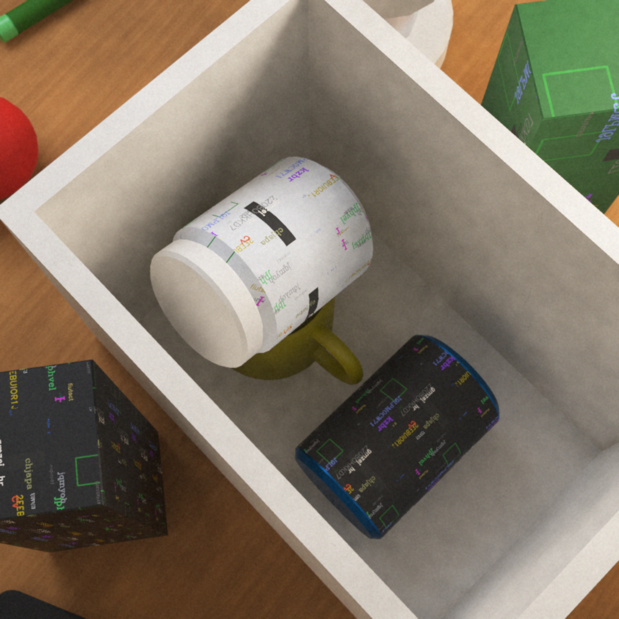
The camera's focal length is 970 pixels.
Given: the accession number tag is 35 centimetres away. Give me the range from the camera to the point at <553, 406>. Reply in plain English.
Approximately 64 centimetres.
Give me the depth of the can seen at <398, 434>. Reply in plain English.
Maybe 56 centimetres.
